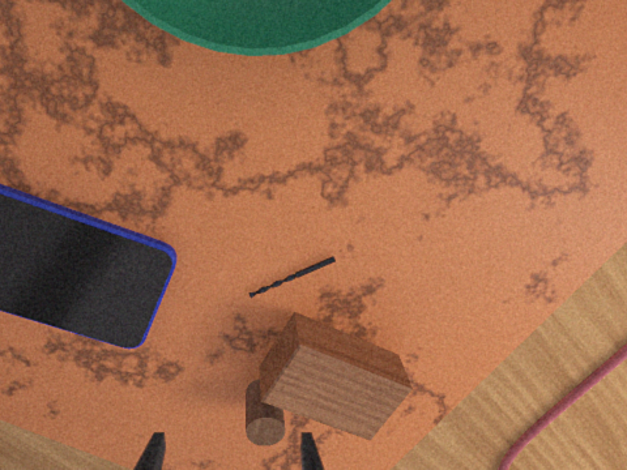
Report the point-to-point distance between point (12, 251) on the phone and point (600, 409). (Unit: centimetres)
40.8

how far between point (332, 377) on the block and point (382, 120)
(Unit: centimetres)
14.8

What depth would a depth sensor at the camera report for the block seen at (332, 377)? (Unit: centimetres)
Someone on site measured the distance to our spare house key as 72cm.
30.2

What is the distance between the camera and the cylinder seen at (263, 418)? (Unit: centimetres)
31

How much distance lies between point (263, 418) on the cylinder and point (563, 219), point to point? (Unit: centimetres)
21.3

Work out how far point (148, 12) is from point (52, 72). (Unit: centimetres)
7.4

